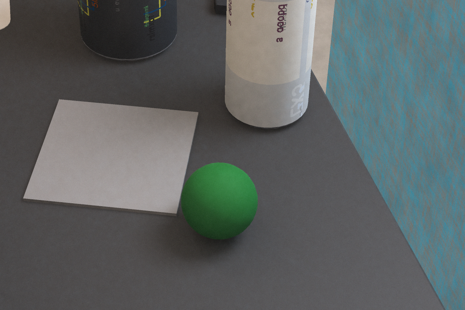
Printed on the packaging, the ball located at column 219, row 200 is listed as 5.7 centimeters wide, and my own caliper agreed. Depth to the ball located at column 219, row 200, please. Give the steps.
Real span ≈ 5.7 cm (given)
Edge pixels: (181, 201), (257, 201)
Span in the image = 257 - 181 = 76 px
Focal length ≈ 1100 px
Depth = focal length * real span / span in the image = 1100 * 5.7 / 76 = 82.5 cm
